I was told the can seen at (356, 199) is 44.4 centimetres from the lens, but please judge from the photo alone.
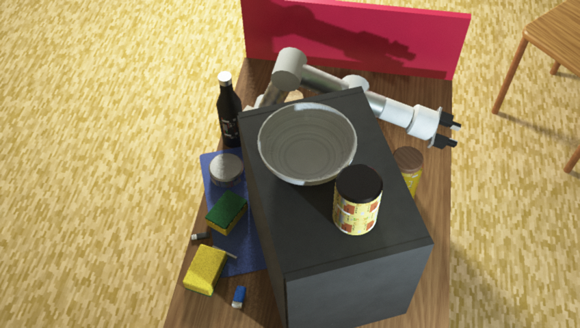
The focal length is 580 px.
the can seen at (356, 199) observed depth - 88.4 centimetres
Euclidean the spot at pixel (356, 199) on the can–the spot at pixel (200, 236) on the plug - 54.9 centimetres
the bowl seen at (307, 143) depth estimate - 107.9 centimetres
